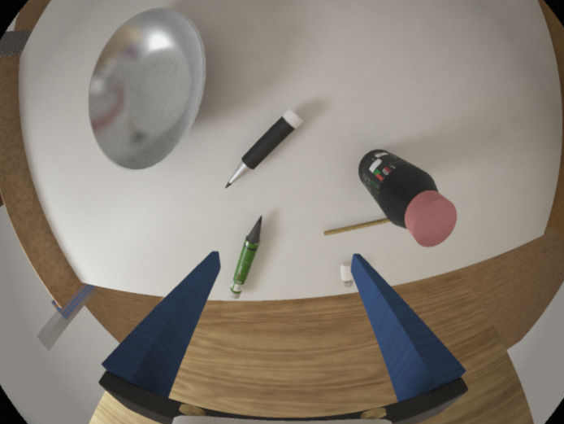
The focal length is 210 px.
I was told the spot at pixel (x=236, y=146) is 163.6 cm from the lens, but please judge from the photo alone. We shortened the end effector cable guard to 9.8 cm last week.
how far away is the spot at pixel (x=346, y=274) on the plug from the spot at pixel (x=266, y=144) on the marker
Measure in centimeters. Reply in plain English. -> Around 17.6 cm.
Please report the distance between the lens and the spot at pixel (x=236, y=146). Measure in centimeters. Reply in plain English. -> About 20.2 cm.
